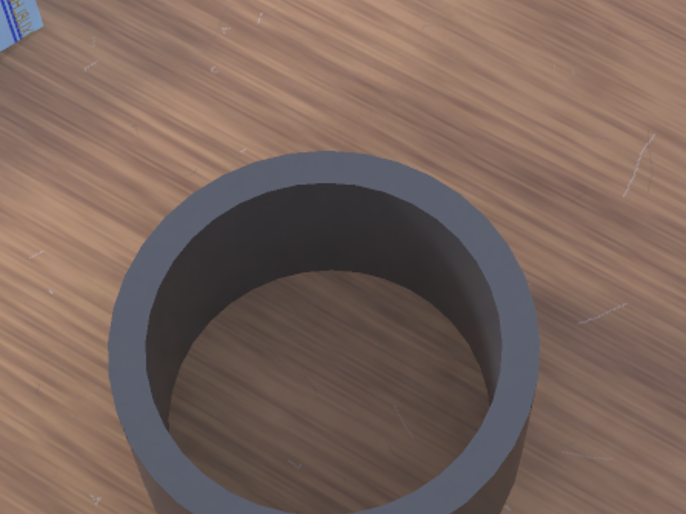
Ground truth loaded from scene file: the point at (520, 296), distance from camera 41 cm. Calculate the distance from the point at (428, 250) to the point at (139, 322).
about 7.1 cm
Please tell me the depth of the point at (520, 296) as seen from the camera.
41 cm
